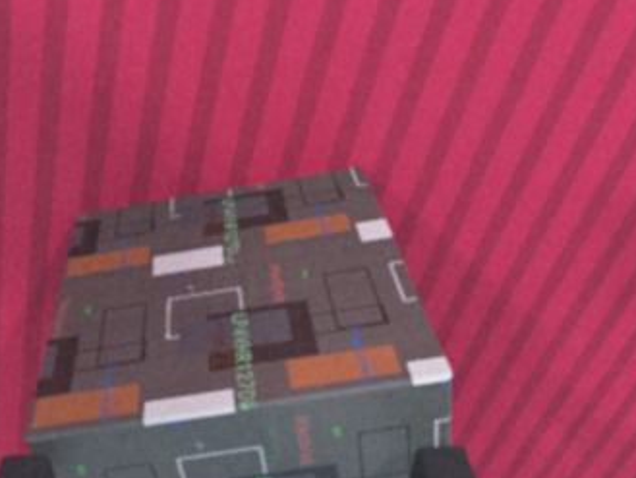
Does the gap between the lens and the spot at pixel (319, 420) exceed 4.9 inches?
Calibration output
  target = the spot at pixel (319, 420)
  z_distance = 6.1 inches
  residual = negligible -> Yes
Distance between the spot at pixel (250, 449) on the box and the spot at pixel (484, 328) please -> ~5.6 inches
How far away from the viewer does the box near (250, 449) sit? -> ~6.2 inches
